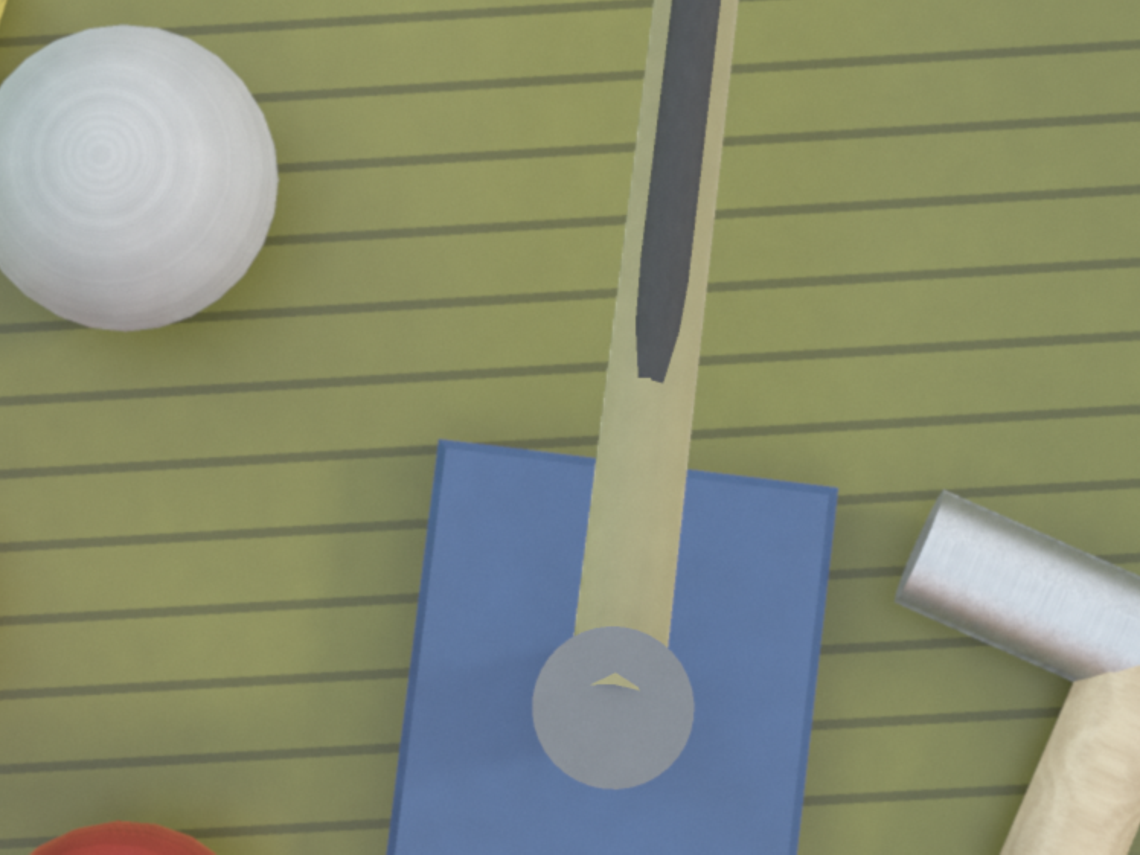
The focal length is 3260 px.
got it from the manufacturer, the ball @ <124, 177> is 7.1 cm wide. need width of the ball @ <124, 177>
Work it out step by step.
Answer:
Real span ~ 7.1 cm (your figure)
There's nothing to calculate: the width is 7.1 cm.
